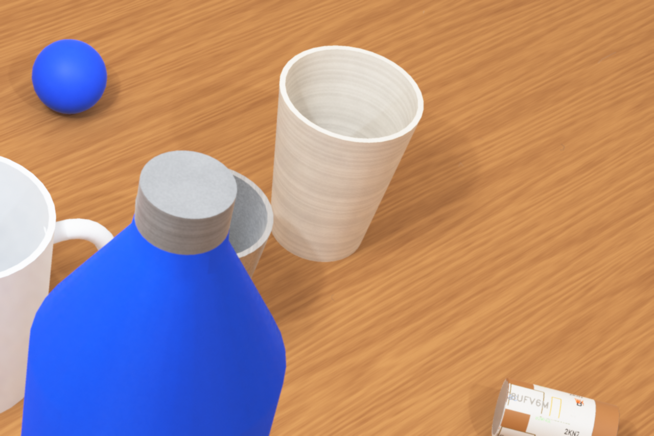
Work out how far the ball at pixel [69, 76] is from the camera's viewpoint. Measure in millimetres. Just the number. 913
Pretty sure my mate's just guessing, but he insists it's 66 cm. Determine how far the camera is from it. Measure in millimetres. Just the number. 913
